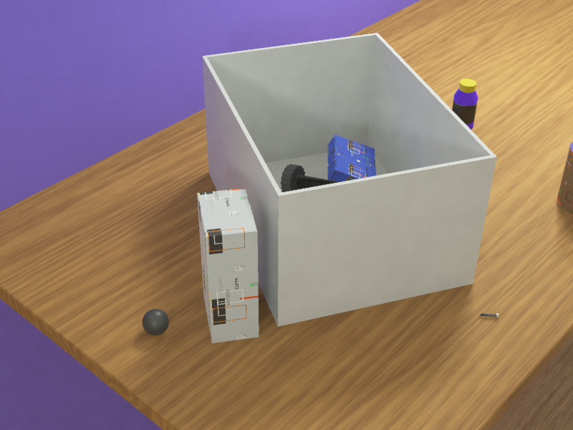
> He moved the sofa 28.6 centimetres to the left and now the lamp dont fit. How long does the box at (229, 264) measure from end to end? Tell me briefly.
20.3 centimetres or so.
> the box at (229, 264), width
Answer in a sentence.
My estimate is 7.3 centimetres.
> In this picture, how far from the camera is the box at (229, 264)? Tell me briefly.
105.7 centimetres from the camera.
